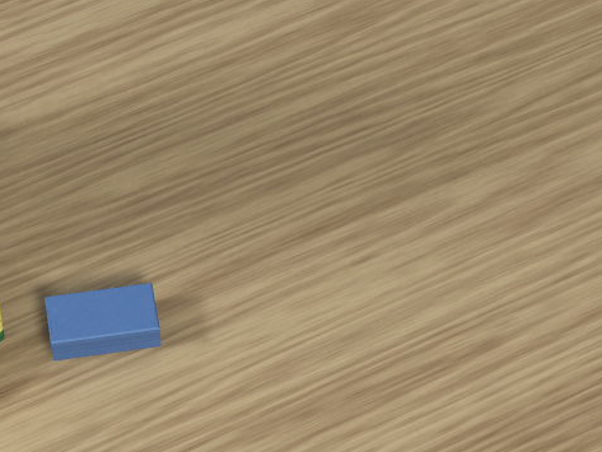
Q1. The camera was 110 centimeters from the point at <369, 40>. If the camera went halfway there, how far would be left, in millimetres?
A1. 550 mm

